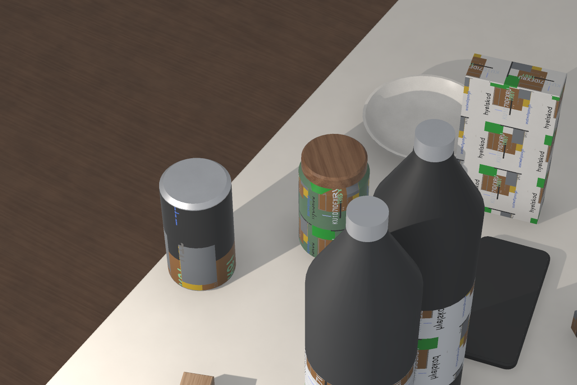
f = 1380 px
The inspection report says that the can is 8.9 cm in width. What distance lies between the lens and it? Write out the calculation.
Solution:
Physical span: about 8.9 cm (given)
Edge pixels: (163, 226), (233, 222)
Span in the image = sqrt((233 - 163)^2 + (226 - 222)^2) = 70 px
Distance = focal length * physical span / span in the image = 1380 * 8.9 / 70 = 175.5 cm
